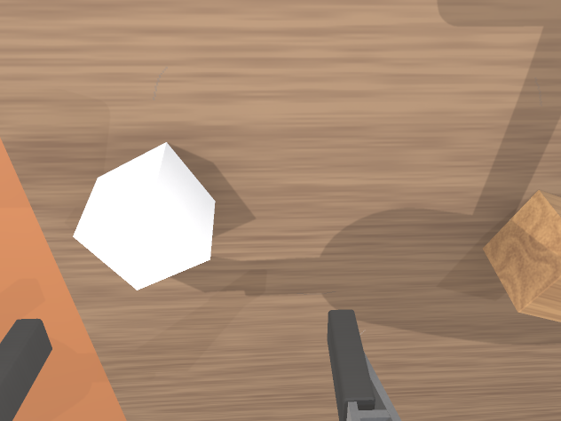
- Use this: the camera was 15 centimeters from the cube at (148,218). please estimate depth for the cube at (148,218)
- 15 centimeters.
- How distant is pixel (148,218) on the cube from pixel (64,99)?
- Roughly 5.2 centimeters.
